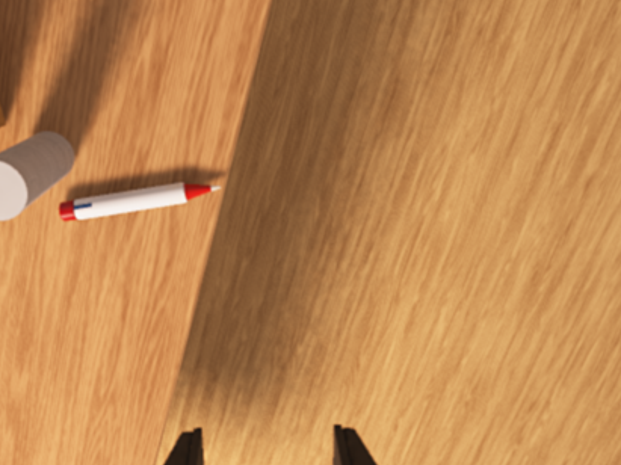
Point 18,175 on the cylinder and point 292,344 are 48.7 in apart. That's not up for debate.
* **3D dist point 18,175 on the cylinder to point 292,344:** 48.7 in
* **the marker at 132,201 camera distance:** 16.4 in
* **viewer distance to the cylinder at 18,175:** 12.7 in
